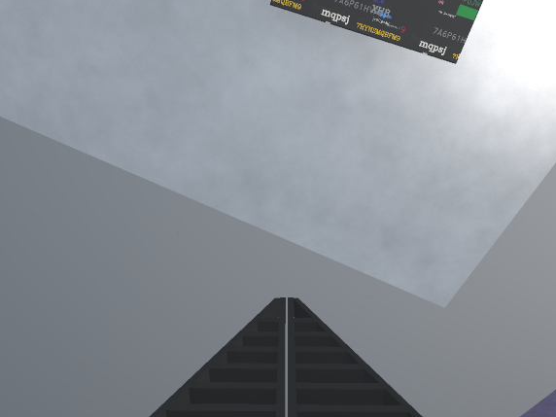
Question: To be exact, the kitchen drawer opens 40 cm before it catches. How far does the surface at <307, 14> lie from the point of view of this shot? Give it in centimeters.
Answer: The depth is 28.2 cm.

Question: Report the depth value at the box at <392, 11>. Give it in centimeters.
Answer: Somewhere near 28.1 cm.

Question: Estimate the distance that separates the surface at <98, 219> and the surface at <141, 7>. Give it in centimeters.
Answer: Around 19.3 cm.

